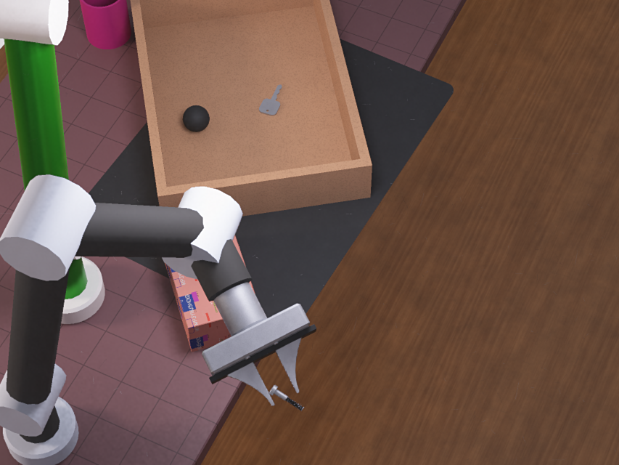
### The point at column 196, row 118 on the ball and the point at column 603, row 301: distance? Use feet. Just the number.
3.4

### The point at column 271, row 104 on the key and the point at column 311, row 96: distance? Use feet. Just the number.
0.2

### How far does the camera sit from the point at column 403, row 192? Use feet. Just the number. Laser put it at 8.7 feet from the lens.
8.7

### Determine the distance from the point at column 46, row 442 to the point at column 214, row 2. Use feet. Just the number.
2.4

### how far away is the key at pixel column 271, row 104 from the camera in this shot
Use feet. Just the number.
6.3

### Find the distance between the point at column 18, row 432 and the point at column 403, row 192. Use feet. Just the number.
4.1

